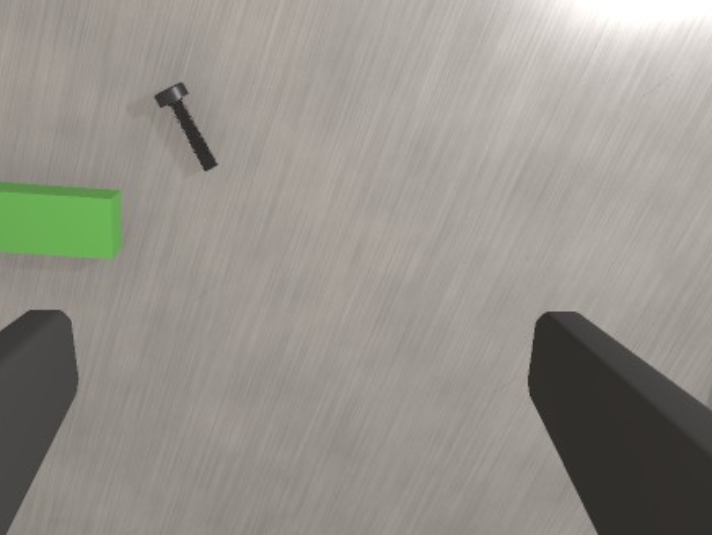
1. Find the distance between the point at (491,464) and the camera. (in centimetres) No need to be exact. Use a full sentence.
Relative to the camera, the point at (491,464) sits at a depth of 38 cm.
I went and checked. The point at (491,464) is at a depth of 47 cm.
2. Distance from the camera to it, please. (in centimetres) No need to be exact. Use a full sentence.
The range from the camera to the point at (491,464) is 47 cm.
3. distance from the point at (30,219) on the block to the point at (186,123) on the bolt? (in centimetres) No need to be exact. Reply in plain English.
Straight-line distance, the point at (30,219) on the block to the point at (186,123) on the bolt: 11 cm.
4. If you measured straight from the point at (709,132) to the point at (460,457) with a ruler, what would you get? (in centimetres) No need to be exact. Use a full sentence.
The 3D distance between the point at (709,132) and the point at (460,457) comes to 27 cm.
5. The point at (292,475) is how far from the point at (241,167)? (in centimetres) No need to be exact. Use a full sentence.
The distance from the point at (241,167) to the point at (292,475) is 23 cm.
